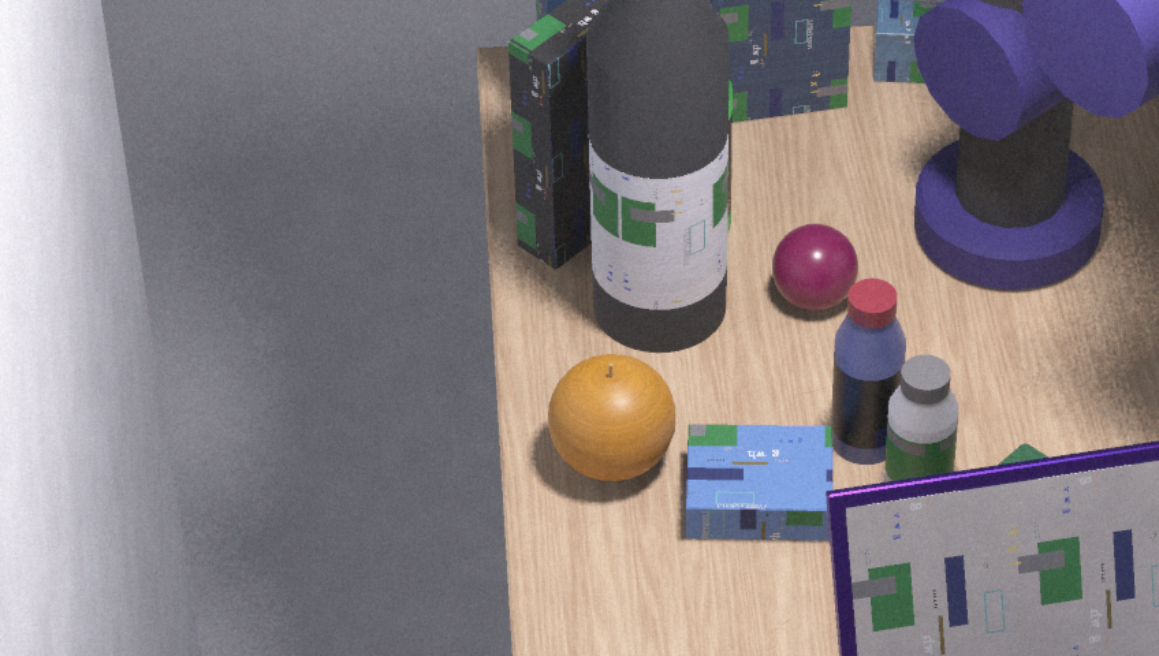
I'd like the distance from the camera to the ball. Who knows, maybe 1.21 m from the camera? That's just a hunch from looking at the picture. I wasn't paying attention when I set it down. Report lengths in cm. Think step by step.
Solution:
Real span ~ 5.5 cm
Opposite edges: (772, 267), (857, 267)
Apparent span = 857 - 772 = 85 px
Focal length ~ 3580 px
Depth = focal length * real span / apparent span = 3580 * 5.5 / 85 = 231.6 cm
